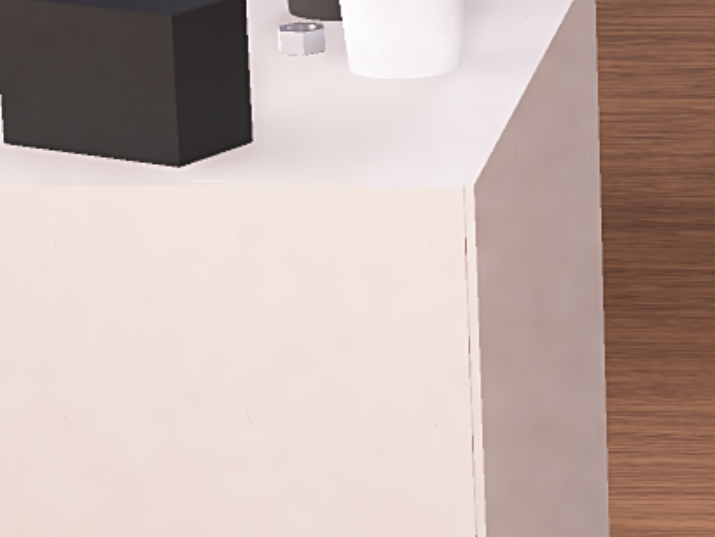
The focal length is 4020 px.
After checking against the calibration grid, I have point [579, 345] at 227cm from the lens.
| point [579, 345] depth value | 227cm. |
